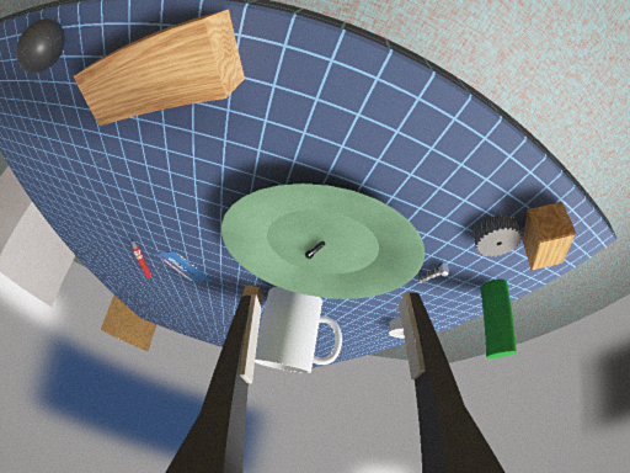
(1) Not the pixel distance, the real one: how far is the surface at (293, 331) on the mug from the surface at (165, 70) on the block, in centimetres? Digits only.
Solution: 30.2
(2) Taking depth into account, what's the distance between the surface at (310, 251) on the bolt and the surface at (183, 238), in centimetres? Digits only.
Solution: 15.8
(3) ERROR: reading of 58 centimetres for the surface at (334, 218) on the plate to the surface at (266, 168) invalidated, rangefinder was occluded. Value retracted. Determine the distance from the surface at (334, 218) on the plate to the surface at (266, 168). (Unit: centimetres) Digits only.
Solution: 6.8
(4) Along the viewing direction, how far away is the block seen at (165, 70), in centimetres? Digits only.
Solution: 10.1
